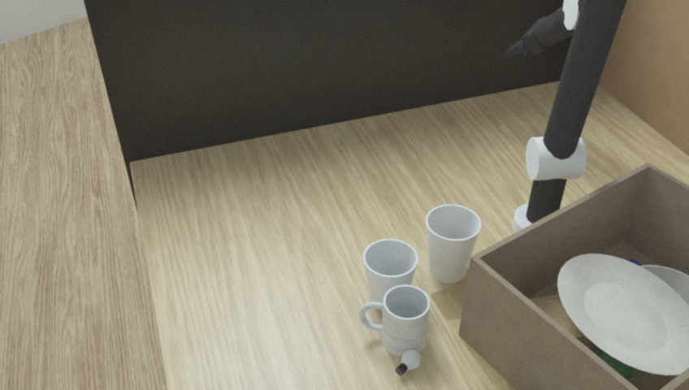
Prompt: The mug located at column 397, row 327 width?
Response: The mug located at column 397, row 327 has a width of 9.4 cm.

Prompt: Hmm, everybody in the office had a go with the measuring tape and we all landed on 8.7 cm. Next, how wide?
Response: Width-wise, the mug located at column 397, row 327 comes in at 8.7 cm.

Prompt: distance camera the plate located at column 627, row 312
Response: The plate located at column 627, row 312 has a depth from the camera of 94.2 cm.

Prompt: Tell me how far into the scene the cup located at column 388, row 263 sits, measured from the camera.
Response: The range from the camera to the cup located at column 388, row 263 is 105.9 cm.

